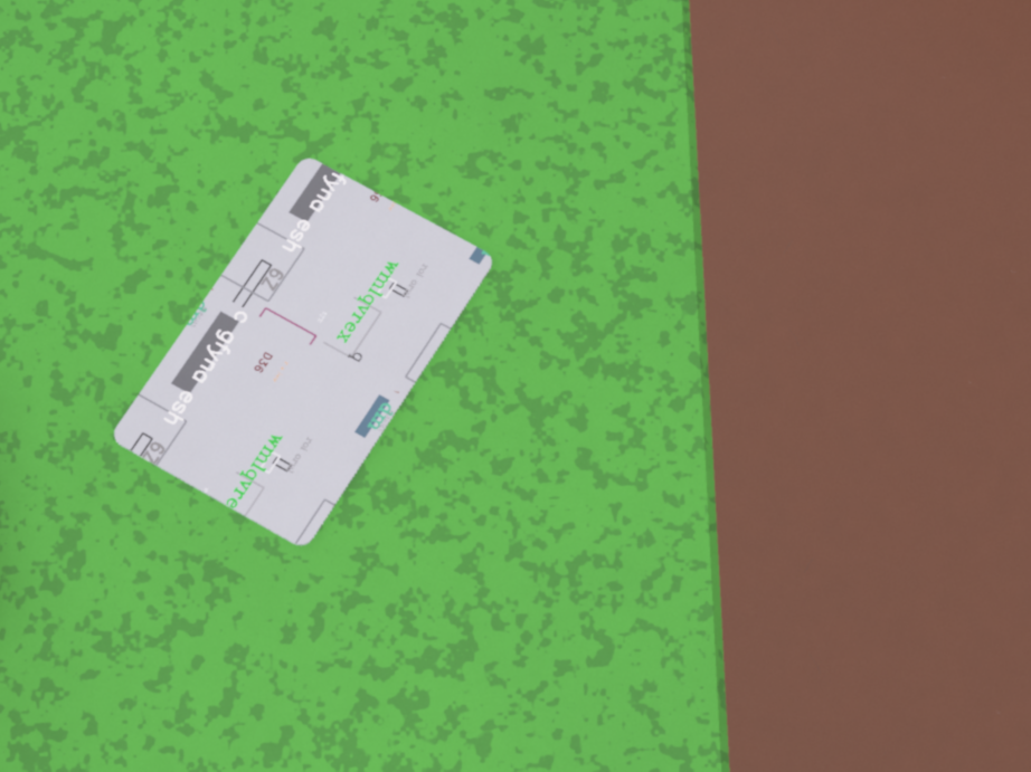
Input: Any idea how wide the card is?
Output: 2.1 inches.
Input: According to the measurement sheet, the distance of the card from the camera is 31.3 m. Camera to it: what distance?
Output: Roughly 31.3 inches. The 31.3 m figure must have the wrong number or unit.
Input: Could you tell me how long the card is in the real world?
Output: 3.4 inches.
